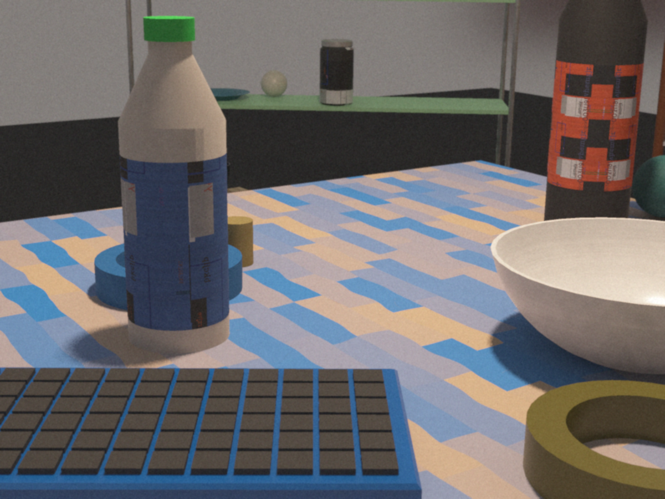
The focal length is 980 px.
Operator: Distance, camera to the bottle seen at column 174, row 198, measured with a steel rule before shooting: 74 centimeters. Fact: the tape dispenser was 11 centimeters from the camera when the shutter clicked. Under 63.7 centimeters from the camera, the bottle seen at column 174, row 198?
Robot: Nope.
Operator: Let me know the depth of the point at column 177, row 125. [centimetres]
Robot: Relative to the camera, the point at column 177, row 125 sits at a depth of 72.6 centimeters.
